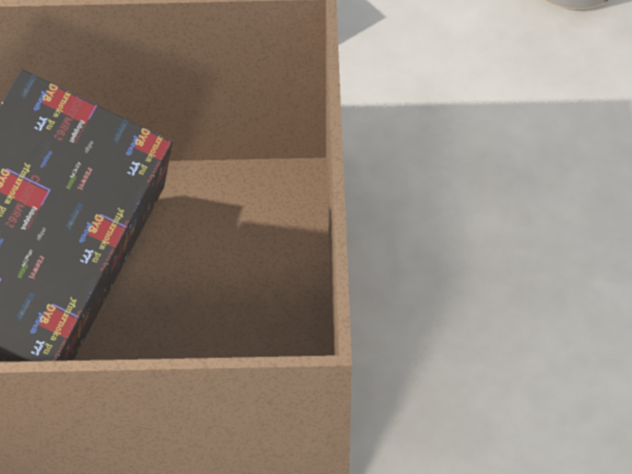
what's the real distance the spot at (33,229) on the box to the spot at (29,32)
209 millimeters.
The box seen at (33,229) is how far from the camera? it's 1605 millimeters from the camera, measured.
1605 millimeters.
